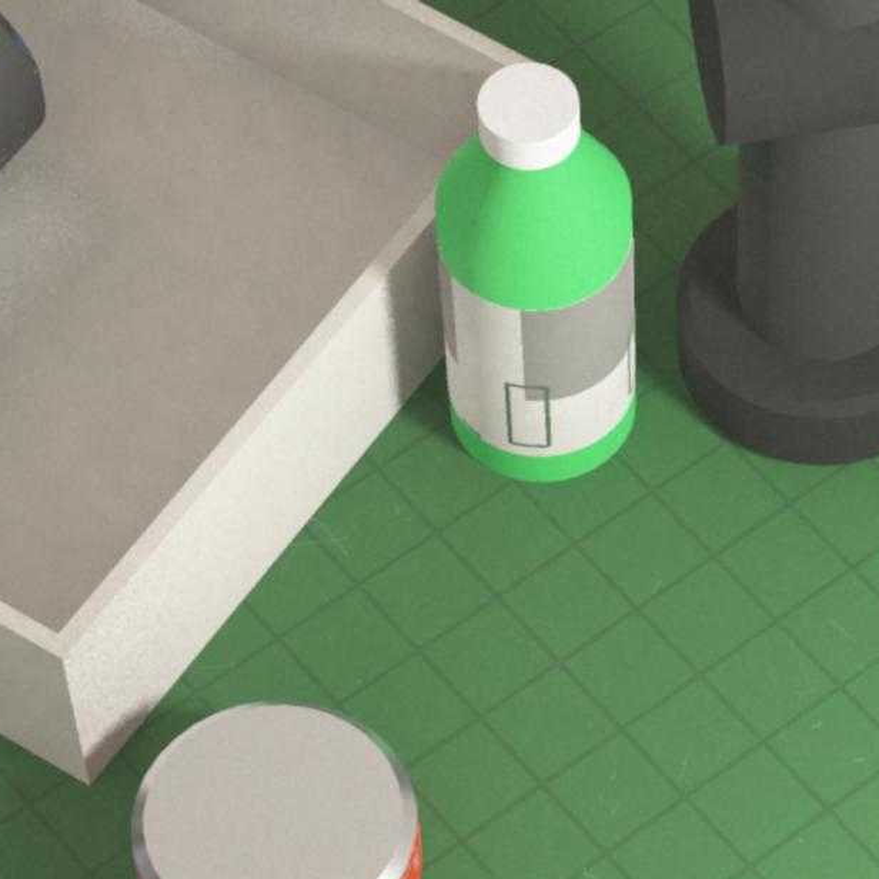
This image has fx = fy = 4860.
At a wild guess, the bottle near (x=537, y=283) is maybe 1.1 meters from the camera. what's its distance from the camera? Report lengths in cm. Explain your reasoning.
Physical size ≈ 5.9 cm
Edges: (439, 279), (633, 265)
Size in the image = √((633 − 439)² + (279 − 265)²) = 195 px
Distance = focal length × physical size / size in the image = 4860 × 5.9 / 195 = 147.0 cm
